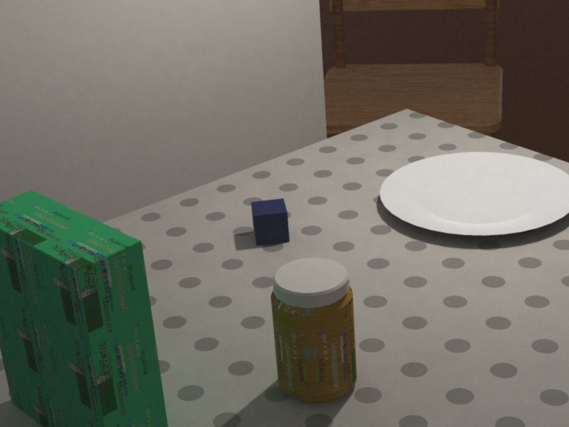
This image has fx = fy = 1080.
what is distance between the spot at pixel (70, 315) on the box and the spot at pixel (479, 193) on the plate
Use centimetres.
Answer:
Approximately 63.6 cm.
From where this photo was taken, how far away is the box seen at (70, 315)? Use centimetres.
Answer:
About 84.1 cm.
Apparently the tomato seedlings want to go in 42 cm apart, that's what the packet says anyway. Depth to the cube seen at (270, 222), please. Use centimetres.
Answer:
Somewhere near 123.5 cm.
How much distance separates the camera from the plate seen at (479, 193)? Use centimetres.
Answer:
It's 132 cm away.
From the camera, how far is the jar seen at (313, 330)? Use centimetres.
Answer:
That's 92.5 cm.
